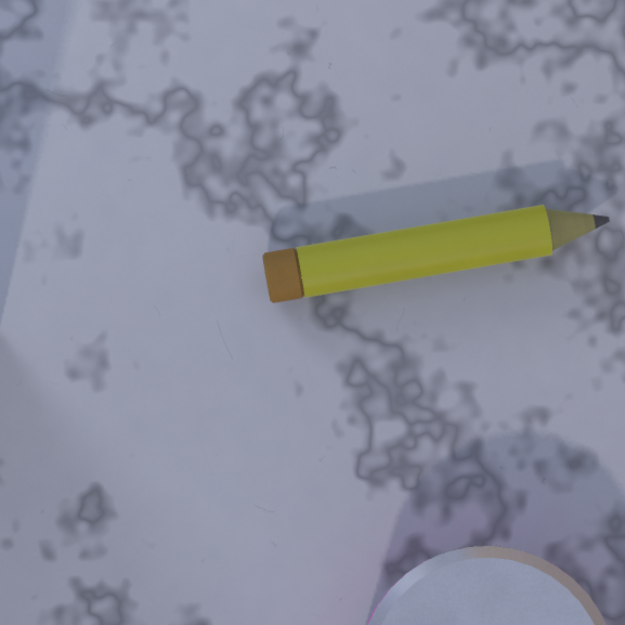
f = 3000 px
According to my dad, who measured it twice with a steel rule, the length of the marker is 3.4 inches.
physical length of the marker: 3.4 inches
